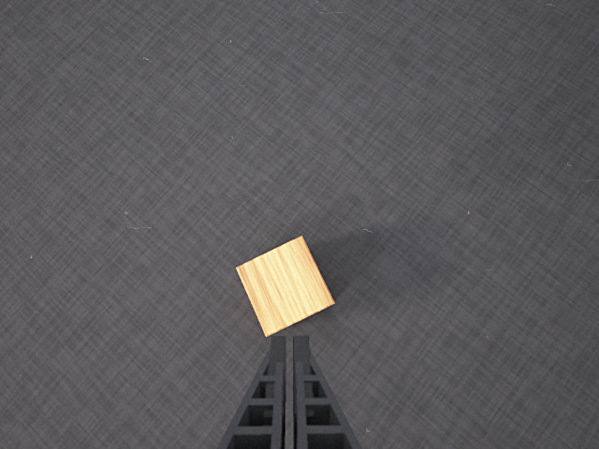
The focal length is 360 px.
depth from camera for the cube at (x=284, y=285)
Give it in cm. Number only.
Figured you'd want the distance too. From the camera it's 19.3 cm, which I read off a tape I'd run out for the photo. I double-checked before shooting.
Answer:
19.3
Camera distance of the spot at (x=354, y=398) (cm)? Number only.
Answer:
21.7
